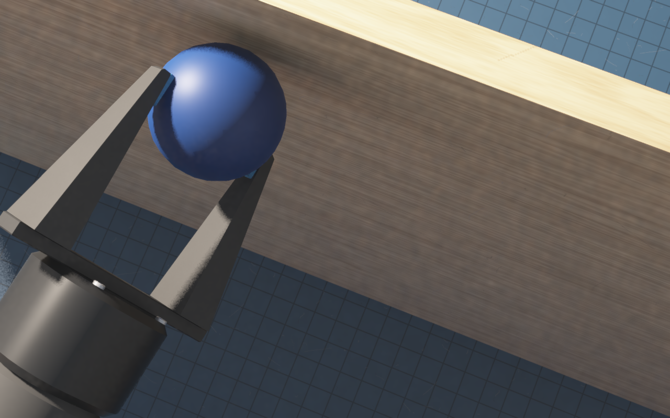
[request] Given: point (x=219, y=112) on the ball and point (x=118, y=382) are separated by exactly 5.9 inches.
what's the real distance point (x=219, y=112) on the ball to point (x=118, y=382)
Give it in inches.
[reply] 5.9 inches
